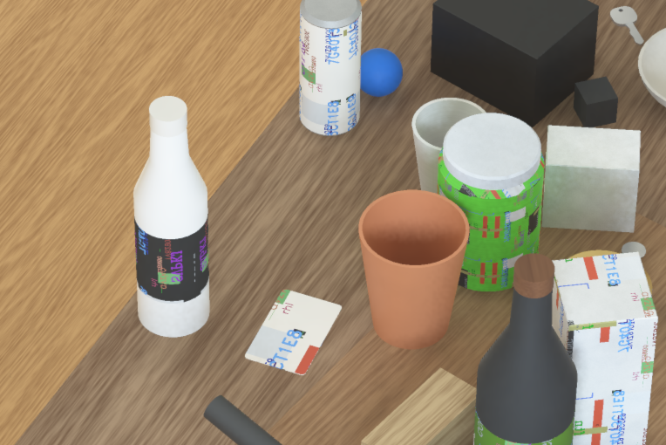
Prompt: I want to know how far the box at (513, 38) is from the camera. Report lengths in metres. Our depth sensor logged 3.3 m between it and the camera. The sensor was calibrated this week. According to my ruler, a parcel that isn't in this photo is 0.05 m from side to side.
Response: 3.3 m.

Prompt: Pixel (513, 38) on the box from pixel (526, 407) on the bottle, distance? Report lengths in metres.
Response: 0.54 m.

